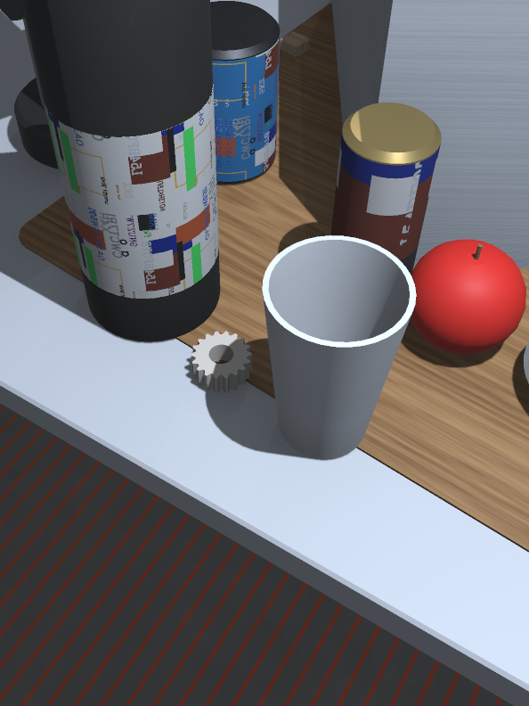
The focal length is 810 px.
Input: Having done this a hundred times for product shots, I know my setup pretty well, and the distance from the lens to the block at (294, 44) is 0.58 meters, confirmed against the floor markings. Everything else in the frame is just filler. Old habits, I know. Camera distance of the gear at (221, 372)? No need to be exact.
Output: It's 0.39 meters away.
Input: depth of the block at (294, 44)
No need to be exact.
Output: That's 0.58 meters.
